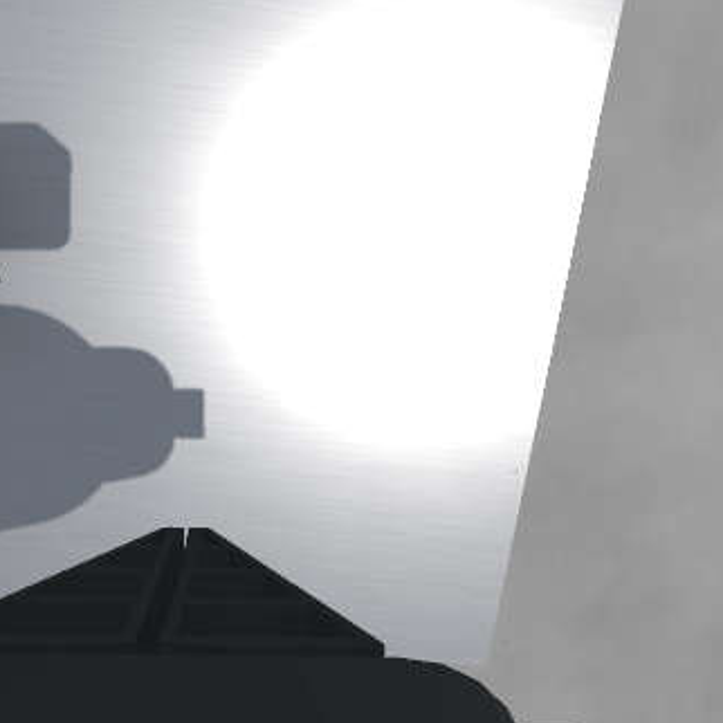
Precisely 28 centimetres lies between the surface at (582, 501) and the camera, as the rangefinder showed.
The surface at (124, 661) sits 7 centimetres from the camera.
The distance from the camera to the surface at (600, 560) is 29 centimetres.
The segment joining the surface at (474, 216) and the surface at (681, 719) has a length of 21 centimetres.
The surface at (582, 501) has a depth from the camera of 28 centimetres.
